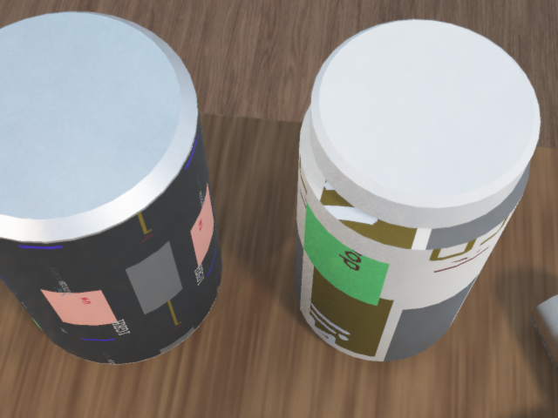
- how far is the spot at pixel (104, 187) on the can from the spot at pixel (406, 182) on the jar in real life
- 7.4 centimetres
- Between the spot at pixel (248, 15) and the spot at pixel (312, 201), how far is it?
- 105.4 centimetres
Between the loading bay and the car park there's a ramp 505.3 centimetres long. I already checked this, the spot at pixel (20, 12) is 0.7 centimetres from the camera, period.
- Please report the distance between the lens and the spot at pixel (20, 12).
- Roughly 123 centimetres. The 0.7 centimetres figure must have the wrong number or unit.
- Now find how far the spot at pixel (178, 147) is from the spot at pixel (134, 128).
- 1.3 centimetres
